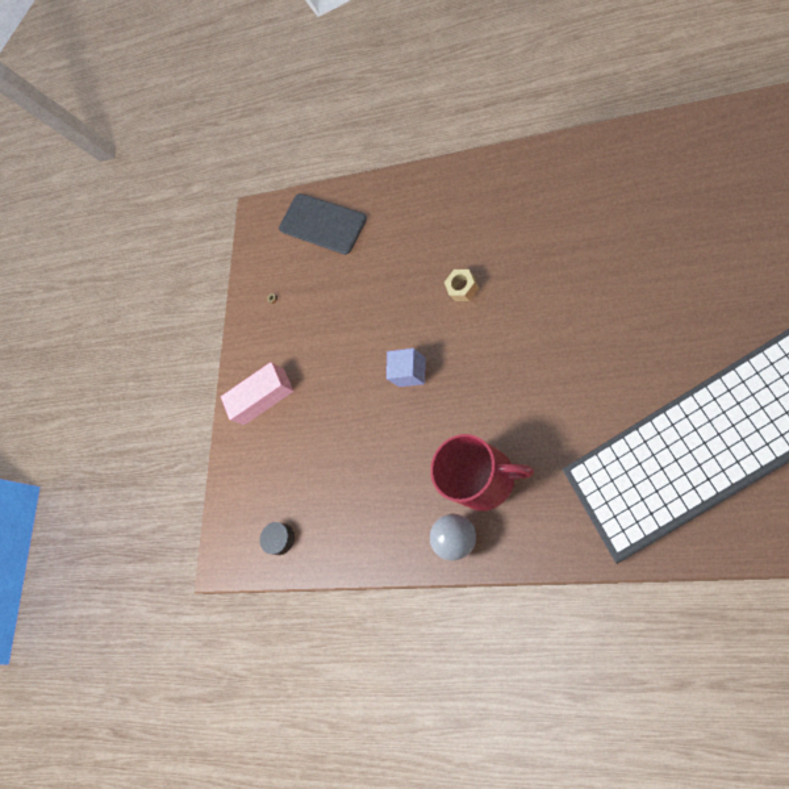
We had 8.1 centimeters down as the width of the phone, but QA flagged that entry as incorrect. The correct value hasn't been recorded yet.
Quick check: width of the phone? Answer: ~6.8 centimeters
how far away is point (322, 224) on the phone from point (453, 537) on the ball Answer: ~54.7 centimeters
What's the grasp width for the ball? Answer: ~5.3 centimeters
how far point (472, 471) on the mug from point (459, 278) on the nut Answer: ~27.3 centimeters
